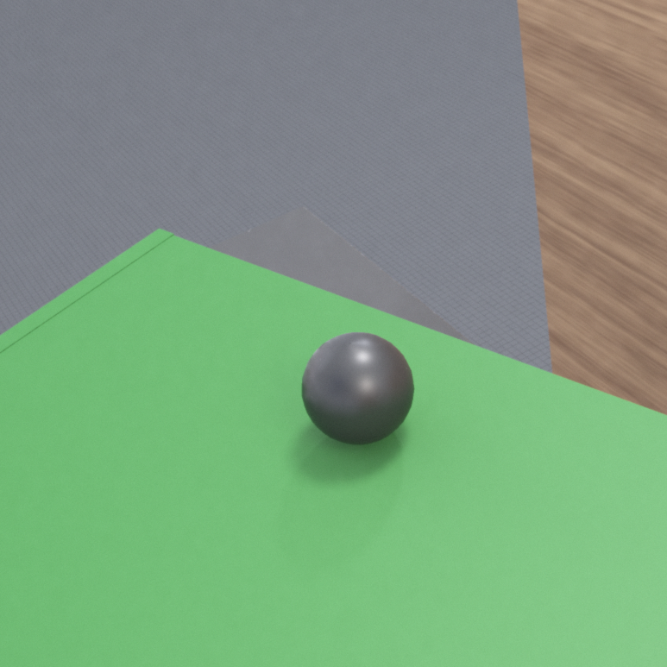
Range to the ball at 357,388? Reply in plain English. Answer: The ball at 357,388 sits 43.2 cm from the camera.
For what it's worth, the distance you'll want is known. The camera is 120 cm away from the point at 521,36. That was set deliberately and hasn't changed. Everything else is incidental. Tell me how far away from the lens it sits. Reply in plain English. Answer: The point at 521,36 sits 120 cm from the camera.
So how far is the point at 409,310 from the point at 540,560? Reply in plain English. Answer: Between the point at 409,310 and the point at 540,560, the distance is 57.2 cm.
